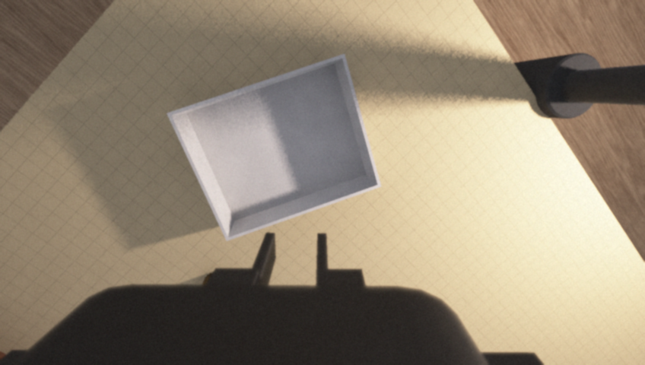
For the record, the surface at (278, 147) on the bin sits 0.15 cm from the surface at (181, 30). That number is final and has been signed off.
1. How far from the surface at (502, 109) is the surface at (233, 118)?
Approximately 38.5 cm.
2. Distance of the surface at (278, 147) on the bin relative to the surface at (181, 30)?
0.15 cm can't be right. It looks like about 18.2 cm.
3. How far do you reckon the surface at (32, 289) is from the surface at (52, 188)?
Approximately 15.7 cm.
